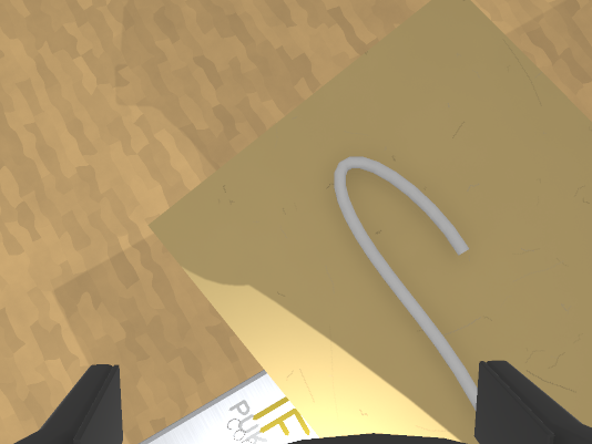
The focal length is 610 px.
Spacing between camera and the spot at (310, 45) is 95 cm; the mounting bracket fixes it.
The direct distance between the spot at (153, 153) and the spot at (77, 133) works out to 12.1 cm.
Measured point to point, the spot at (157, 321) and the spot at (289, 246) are 62.8 cm apart.
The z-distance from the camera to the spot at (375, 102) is 28.6 cm.
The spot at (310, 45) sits 95 cm from the camera.
